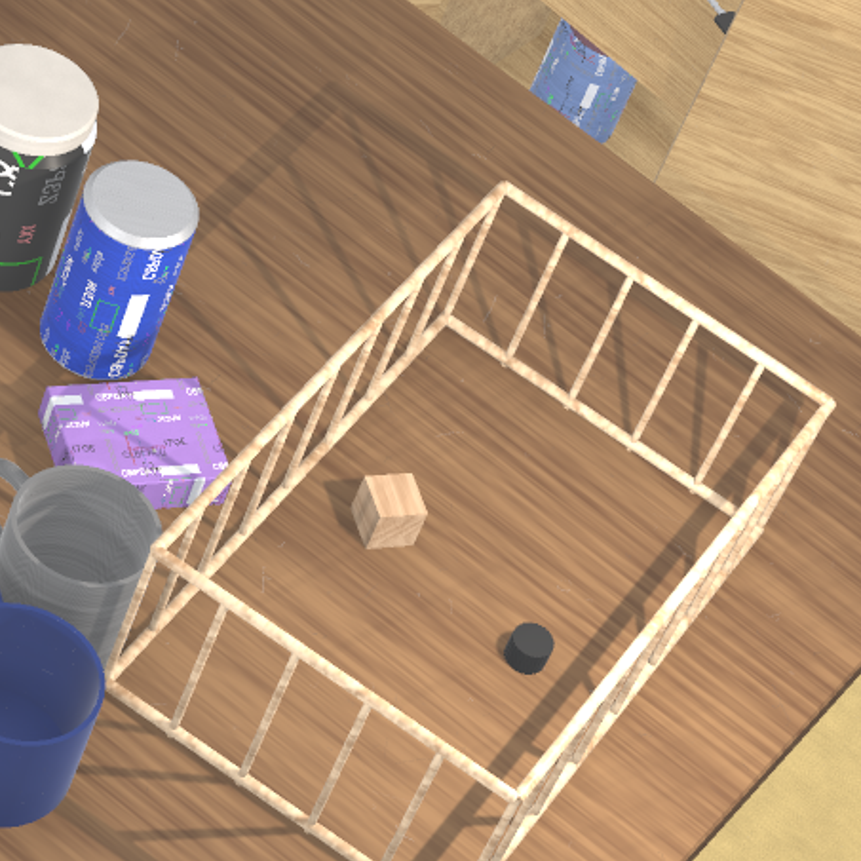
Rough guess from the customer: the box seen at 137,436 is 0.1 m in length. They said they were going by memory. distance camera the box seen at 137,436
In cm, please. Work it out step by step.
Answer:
Real size ≈ 9.6 cm
Edge pixels: (50, 450), (219, 440)
Size in pixels = √((219 - 50)² + (450 - 440)²) = 169 px
Focal length ≈ 3930 px
Distance from the camera = focal length · real size / size in pixels = 3930 · 9.6 / 169 = 223.2 cm
